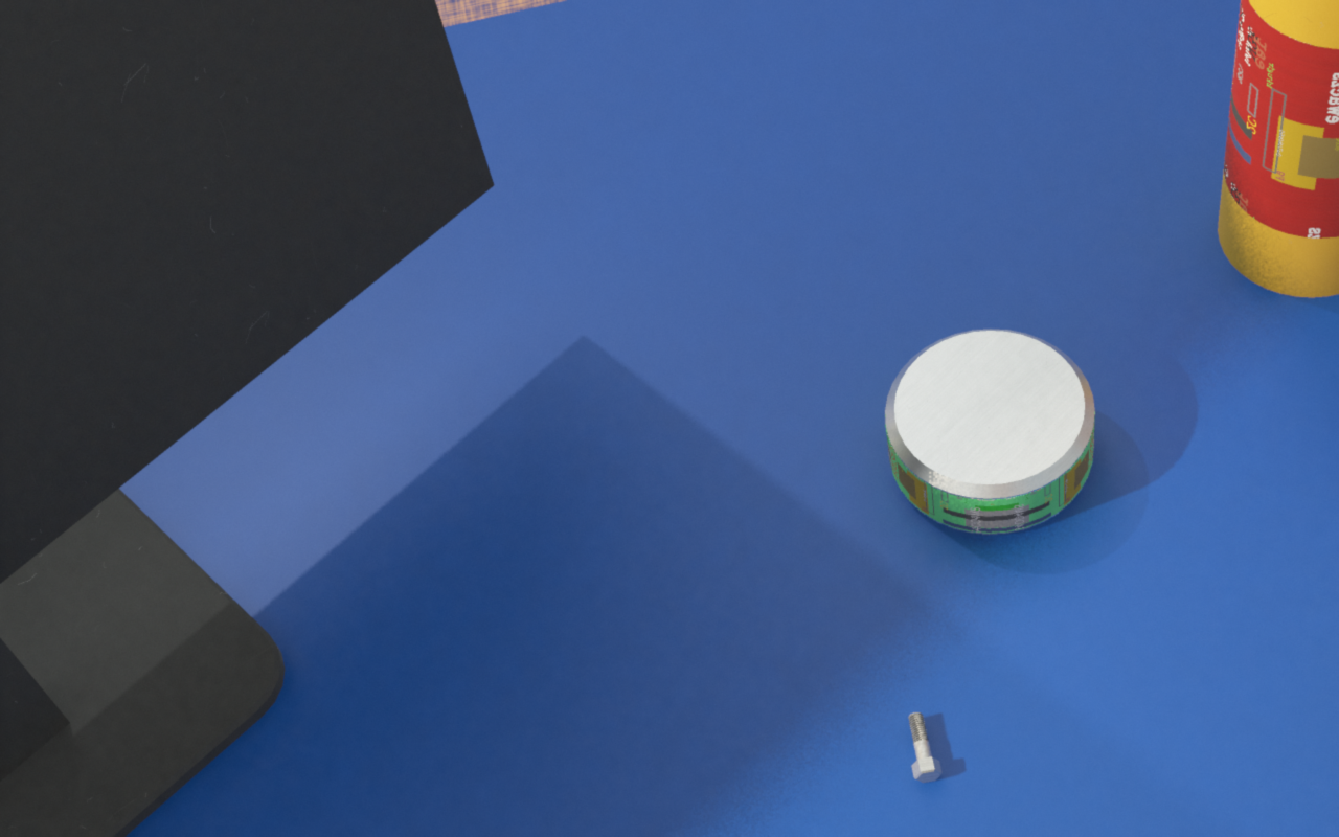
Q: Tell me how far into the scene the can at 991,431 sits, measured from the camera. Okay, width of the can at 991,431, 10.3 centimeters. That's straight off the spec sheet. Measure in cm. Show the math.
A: Real size = 10.3 cm (your figure)
Edges: (886, 431), (1093, 431)
Size in pixels = 1093 - 886 = 207 px
Focal length ~ 2100 px
Distance = focal length * real size / size in pixels = 2100 * 10.3 / 207 = 104.5 cm
